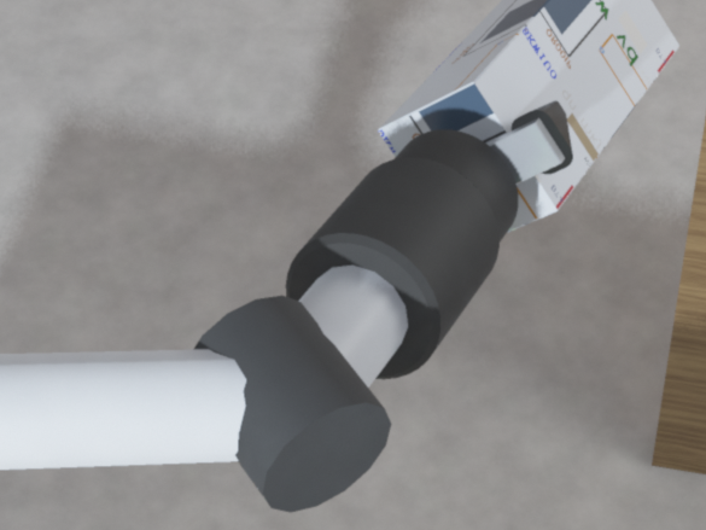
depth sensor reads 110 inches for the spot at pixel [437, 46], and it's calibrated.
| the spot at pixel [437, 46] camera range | 110 inches |
